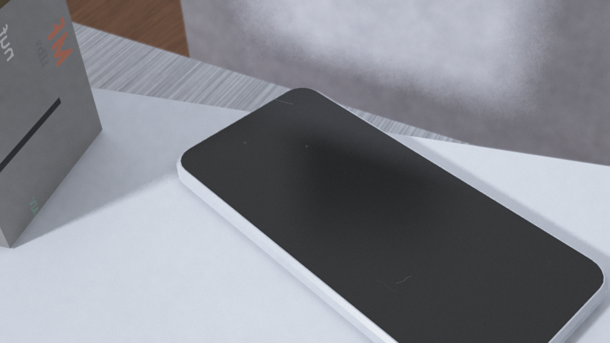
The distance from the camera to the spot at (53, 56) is 0.278 metres.
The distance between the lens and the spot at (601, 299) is 0.244 metres.
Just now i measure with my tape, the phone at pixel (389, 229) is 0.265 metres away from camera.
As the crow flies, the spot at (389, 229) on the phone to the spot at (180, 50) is 1.431 metres.
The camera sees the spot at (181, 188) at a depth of 0.296 metres.
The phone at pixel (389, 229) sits 0.265 metres from the camera.
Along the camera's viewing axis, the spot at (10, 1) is 0.249 metres out.
